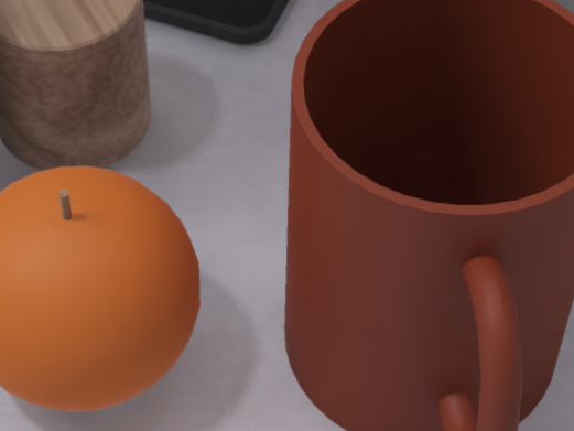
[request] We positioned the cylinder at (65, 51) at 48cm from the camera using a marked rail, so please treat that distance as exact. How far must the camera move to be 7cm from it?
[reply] 41cm
